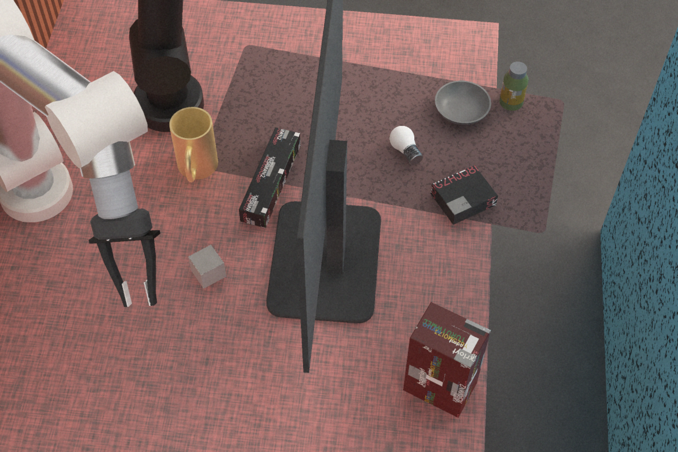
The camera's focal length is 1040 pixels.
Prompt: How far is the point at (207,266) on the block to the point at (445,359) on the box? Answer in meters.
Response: My estimate is 0.43 m.

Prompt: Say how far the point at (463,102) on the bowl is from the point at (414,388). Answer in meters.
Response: They're about 0.58 m apart.

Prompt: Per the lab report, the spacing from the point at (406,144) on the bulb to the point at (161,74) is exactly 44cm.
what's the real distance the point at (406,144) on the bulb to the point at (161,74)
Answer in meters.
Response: I get 0.44 m.

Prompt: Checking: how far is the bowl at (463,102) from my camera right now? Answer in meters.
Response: The depth is 1.94 m.

